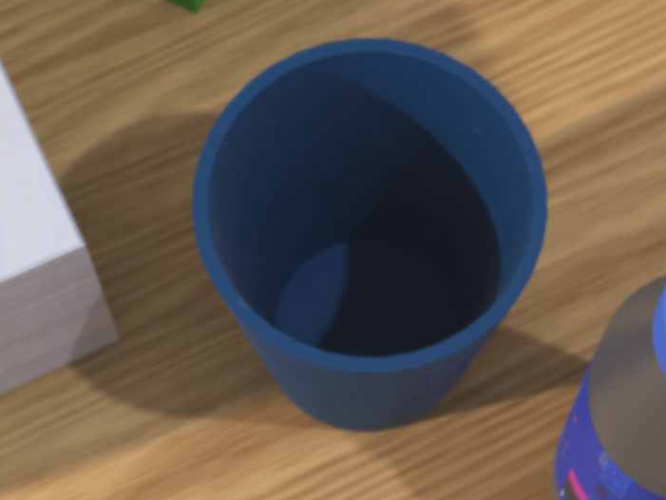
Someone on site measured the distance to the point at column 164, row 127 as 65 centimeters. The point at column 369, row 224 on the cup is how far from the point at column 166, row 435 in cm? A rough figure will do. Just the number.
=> 9
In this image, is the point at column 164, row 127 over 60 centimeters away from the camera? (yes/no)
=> yes
